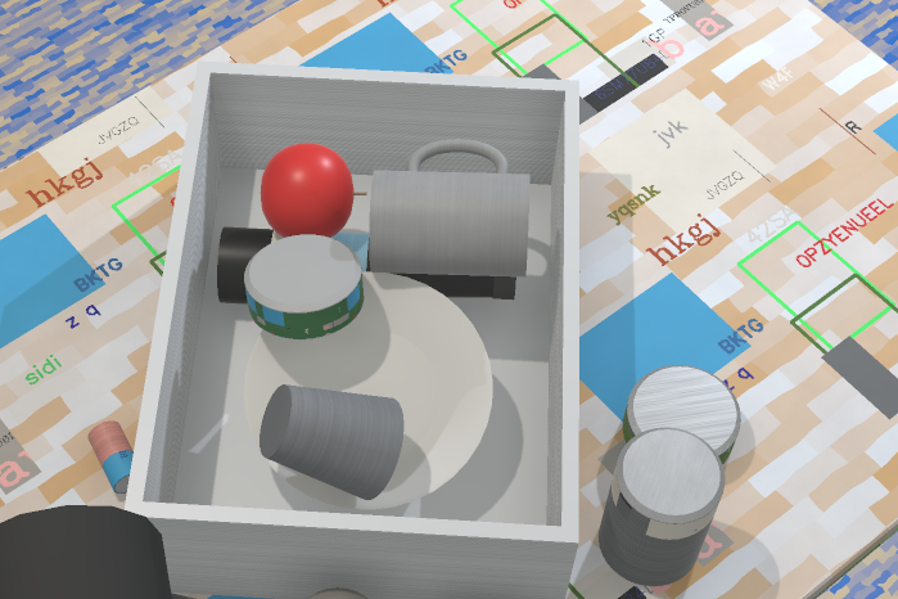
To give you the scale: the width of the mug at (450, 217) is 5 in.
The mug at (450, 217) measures 5 in across.
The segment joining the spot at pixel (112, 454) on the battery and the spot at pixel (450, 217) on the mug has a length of 13 in.
